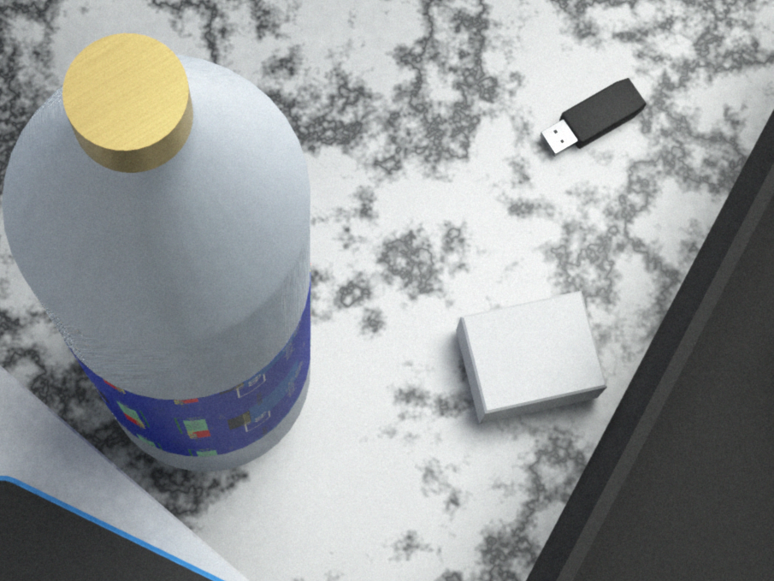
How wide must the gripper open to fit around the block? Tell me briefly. 5 cm
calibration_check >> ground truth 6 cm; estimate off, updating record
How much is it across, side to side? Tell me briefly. 6 cm
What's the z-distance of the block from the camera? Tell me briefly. It's 73 cm away.
